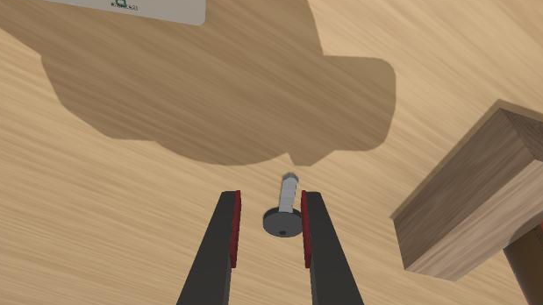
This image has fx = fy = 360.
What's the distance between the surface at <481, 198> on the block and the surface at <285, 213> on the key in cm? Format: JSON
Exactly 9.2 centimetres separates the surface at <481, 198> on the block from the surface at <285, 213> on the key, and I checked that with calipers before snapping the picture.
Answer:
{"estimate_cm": 9.2}
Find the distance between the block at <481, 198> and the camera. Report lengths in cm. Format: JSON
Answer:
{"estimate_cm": 13.8}
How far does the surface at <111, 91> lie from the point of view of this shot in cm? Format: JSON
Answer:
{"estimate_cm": 14.8}
